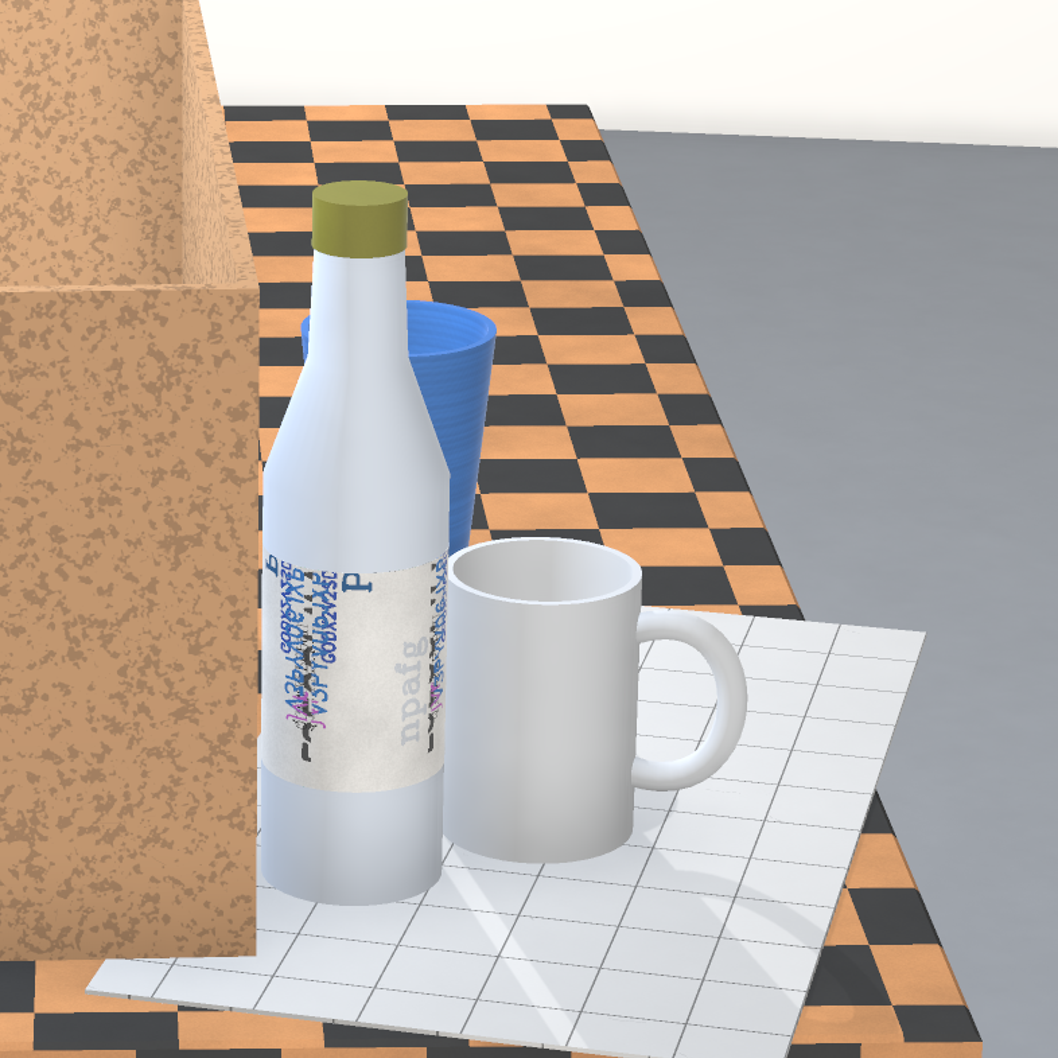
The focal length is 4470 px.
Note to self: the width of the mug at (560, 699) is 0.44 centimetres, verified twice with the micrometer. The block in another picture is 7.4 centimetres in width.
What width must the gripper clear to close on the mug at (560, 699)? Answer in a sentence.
That 0.44 centimetres doesn't fit this picture. I'd estimate 10 centimetres.

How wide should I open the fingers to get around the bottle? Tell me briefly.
6 centimetres wide.

